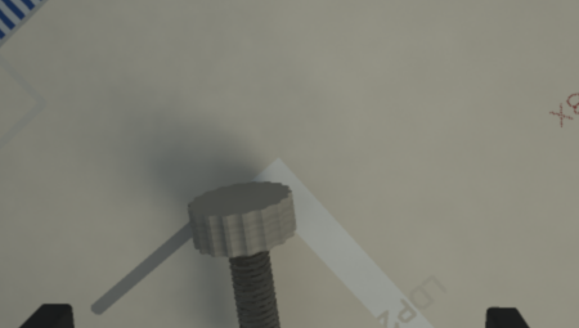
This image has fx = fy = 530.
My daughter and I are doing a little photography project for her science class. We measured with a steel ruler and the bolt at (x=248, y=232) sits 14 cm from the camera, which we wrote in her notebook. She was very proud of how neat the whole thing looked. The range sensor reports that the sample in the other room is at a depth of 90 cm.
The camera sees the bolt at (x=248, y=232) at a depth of 14 cm.
